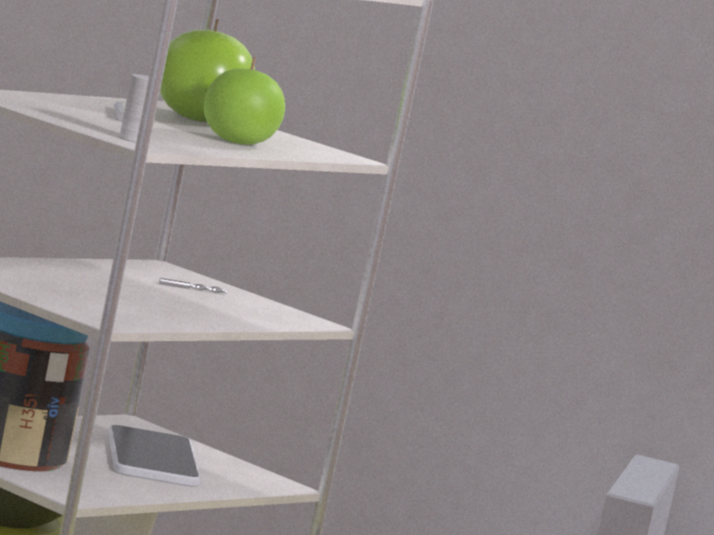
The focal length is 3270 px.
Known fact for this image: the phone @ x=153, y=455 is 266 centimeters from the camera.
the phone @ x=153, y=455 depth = 266 centimeters
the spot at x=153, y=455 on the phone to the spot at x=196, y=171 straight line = 339 centimeters
